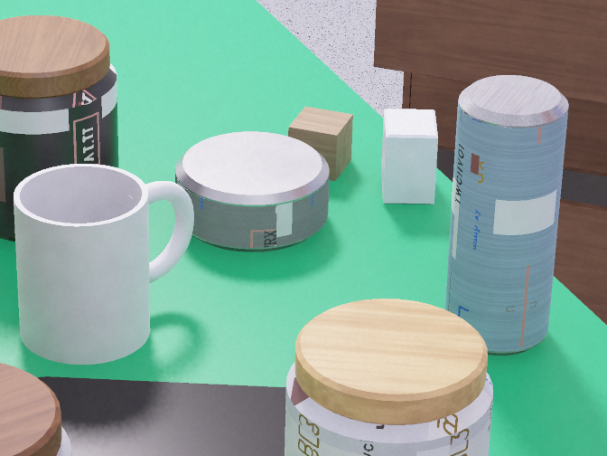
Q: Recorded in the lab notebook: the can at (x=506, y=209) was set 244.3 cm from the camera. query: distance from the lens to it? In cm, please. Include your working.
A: Depth ≈ 244.3 cm (as stated)
So the depth is 244.3 cm.
